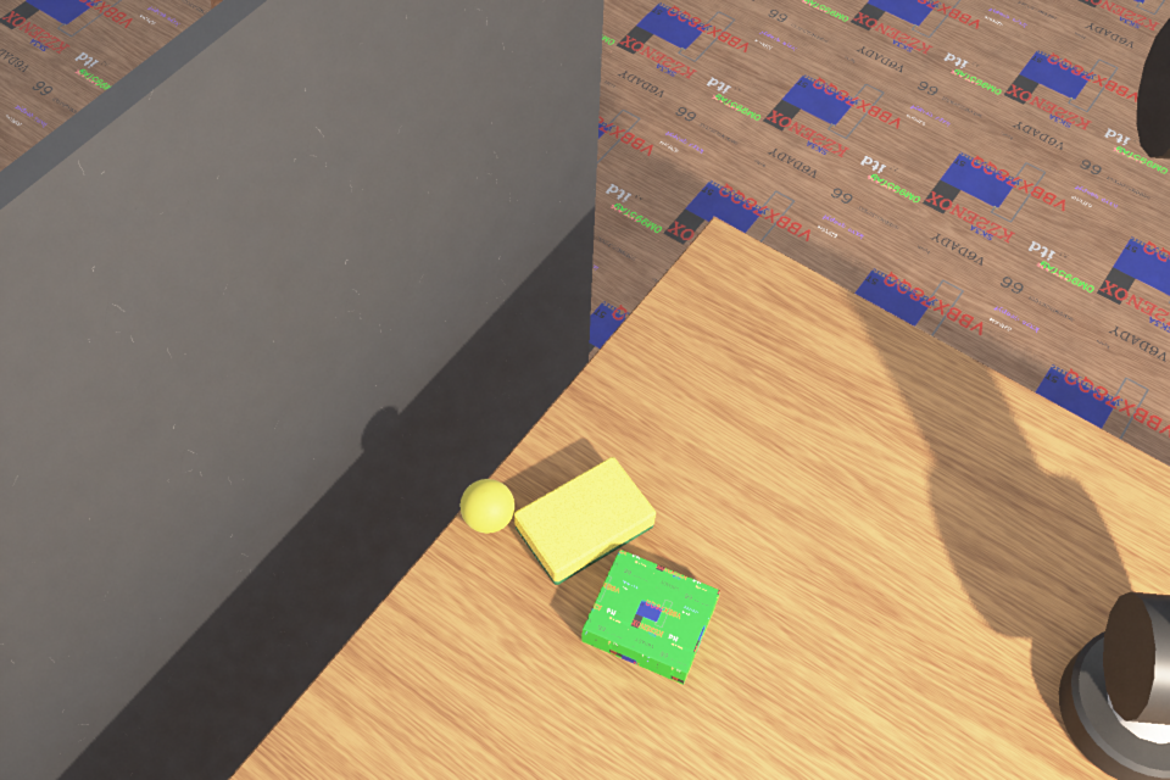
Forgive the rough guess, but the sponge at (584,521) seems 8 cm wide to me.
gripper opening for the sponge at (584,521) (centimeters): 7
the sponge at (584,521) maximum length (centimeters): 10
